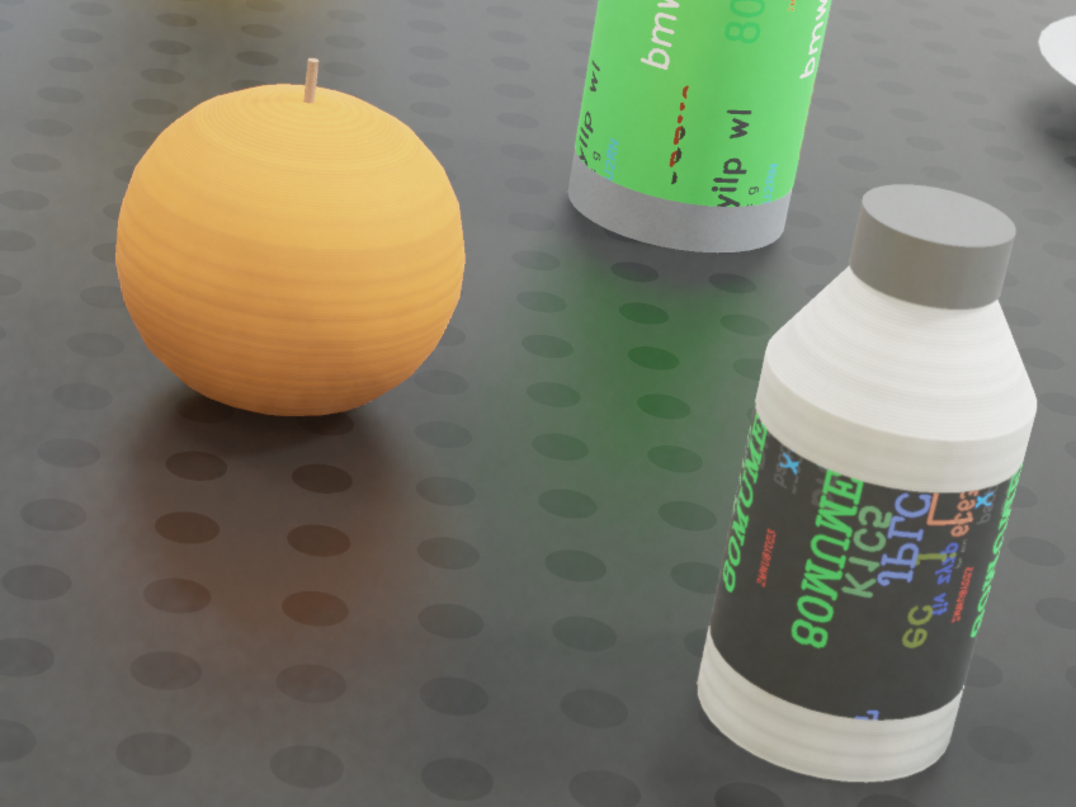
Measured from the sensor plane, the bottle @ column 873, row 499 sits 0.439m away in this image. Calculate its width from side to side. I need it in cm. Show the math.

Distance from the camera ~ 43.9 cm, as given
Endpoints: (745, 449), (1007, 515)
Span in pixels = sqrt((1007 - 745)**2 + (515 - 449)**2) = 270 px
Focal length ~ 2480 px
Physical span = distance from the camera * span in pixels / focal length = 43.9 * 270 / 2480 = 4.8 cm
